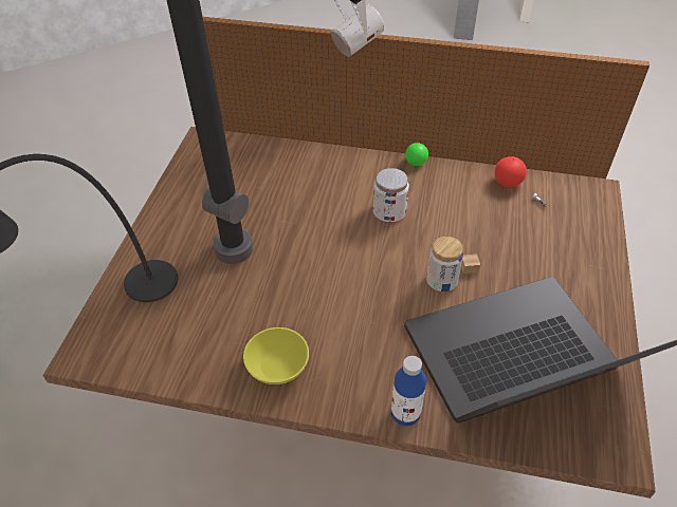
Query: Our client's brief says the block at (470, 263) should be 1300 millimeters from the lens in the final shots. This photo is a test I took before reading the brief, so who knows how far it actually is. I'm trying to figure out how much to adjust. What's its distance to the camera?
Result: 1396 millimeters from the camera.
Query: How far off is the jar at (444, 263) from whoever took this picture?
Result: The depth is 1309 millimeters.
